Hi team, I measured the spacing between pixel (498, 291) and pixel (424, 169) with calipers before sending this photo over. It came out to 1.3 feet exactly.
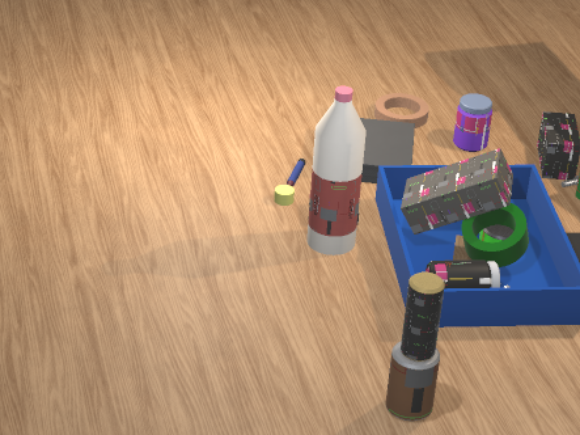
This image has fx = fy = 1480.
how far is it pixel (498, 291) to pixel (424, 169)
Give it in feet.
1.3 feet
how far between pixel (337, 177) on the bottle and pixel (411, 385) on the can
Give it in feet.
around 1.5 feet
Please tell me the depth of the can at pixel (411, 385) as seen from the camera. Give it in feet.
around 7.4 feet
